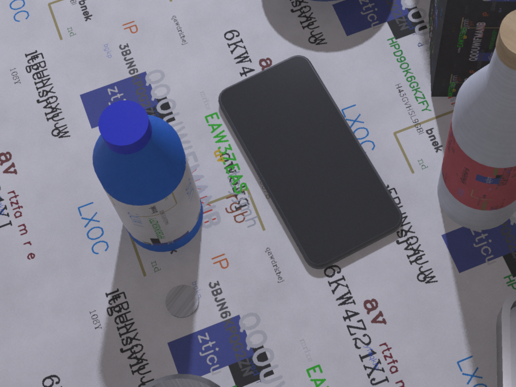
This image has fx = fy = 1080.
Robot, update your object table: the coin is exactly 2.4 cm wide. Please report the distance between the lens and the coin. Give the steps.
True span = 2.4 cm (from the question)
Endpoints: (170, 313), (194, 289)
Span in the image = sqrt((194 - 170)^2 + (313 - 289)^2) = 34 px
Depth = focal length * true span / span in the image = 1080 * 2.4 / 34 = 76.2 cm
